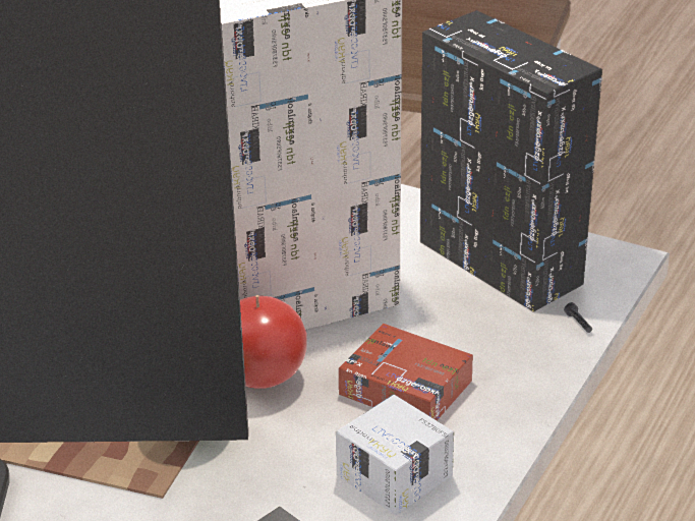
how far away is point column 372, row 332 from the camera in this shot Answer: 133.8 cm
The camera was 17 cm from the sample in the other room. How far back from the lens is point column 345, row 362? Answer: 125.8 cm
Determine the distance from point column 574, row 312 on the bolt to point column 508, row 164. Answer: 14.1 cm
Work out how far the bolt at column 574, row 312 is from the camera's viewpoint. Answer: 134.3 cm
